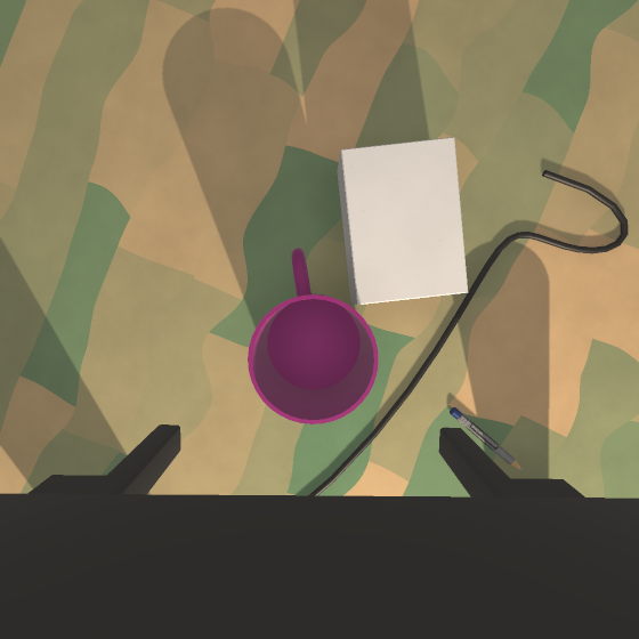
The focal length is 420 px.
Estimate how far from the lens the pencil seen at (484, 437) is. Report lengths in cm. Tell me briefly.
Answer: Depth: 38.1 centimetres.
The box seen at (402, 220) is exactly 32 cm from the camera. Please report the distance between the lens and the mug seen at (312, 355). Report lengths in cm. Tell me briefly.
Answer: It's 38.2 centimetres away.
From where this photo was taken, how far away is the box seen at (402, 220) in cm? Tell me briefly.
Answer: You said it's 32 centimetres.
